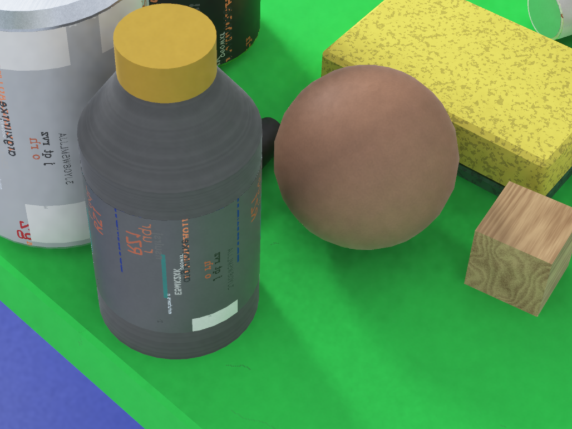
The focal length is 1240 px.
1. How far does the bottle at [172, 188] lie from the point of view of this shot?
approx. 0.368 m
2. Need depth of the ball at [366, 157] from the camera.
approx. 0.417 m
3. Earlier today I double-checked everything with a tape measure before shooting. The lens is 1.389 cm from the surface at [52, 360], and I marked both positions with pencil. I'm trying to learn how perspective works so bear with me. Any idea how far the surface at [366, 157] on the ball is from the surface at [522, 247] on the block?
approx. 0.064 m
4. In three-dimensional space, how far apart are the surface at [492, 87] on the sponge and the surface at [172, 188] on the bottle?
approx. 0.171 m
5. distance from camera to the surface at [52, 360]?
That 1.389 cm doesn't fit this picture. I'd estimate 1.389 m.
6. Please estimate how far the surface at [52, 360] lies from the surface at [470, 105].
approx. 0.99 m
